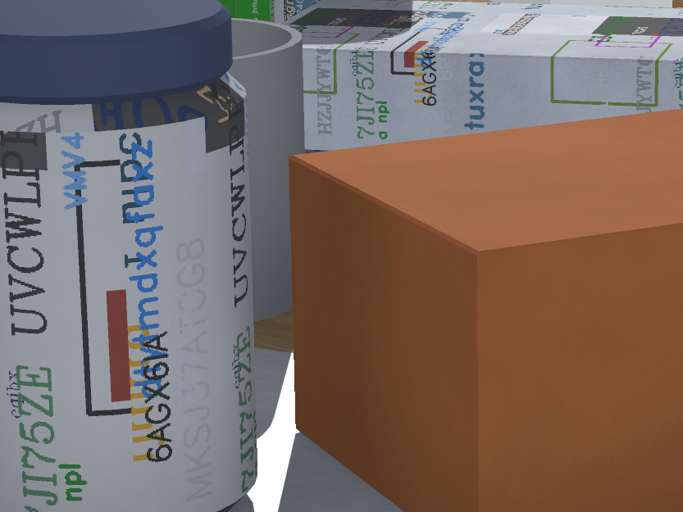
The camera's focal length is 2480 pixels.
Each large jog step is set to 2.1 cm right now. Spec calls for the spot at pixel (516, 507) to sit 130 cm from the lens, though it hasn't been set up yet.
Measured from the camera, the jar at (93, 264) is 53.7 cm away.
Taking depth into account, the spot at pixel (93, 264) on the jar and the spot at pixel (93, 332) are 1.5 cm apart.
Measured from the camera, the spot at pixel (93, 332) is 54.1 cm away.
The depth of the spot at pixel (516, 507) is 54.5 cm.
